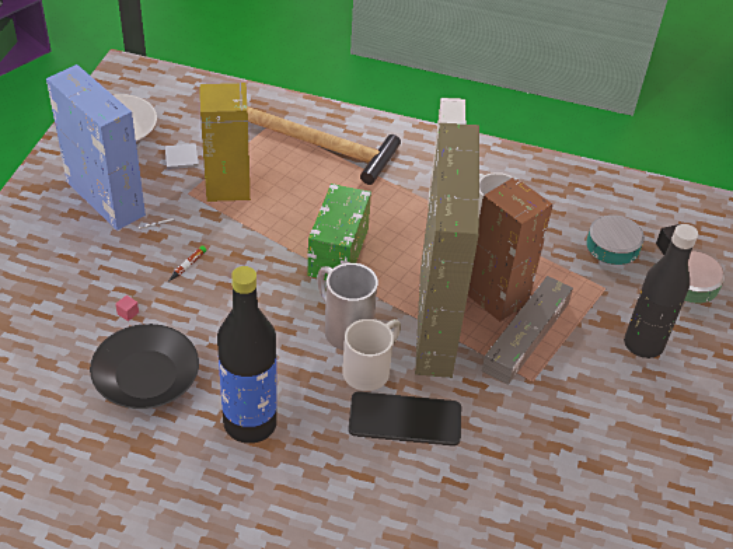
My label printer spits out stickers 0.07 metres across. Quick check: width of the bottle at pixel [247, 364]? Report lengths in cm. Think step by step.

Depth ≈ 143.7 cm
Opposite edges: (219, 355), (275, 354)
Span in the image = √((275 - 219)² + (355 - 354)²) = 56 px
Focal length ≈ 1130 px
Real span = depth · span in the image / focal length = 143.7 · 56 / 1130 = 7.1 cm
